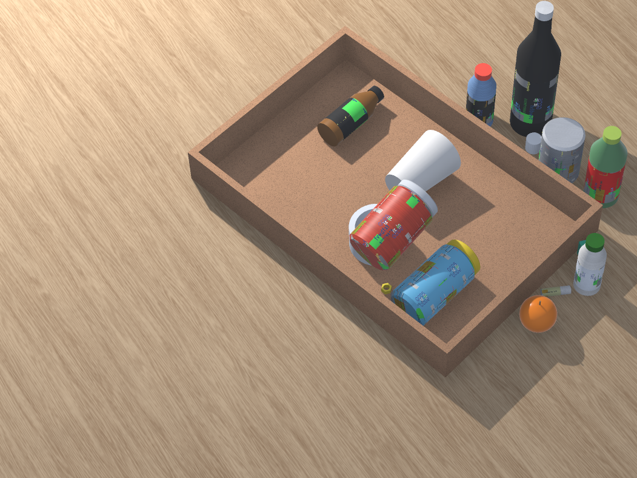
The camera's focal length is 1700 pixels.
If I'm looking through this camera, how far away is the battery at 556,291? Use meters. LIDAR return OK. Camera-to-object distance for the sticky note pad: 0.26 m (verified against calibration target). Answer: That's 2.86 m.
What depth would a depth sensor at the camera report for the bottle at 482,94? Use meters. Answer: About 3 m from the camera.
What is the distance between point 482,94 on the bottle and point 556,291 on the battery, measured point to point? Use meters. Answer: It's about 0.39 m.
